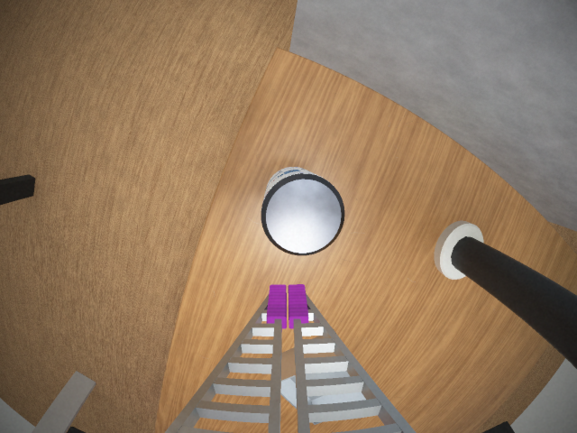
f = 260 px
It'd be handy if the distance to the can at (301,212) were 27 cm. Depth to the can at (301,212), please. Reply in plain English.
The distance from the camera to the can at (301,212) is 20 cm.
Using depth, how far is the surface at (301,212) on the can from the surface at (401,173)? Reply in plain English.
The surface at (301,212) on the can and the surface at (401,173) are 19 cm apart.
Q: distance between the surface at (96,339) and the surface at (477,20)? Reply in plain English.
The distance from the surface at (96,339) to the surface at (477,20) is 212 cm.
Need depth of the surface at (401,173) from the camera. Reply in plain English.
The surface at (401,173) is at a depth of 32 cm.
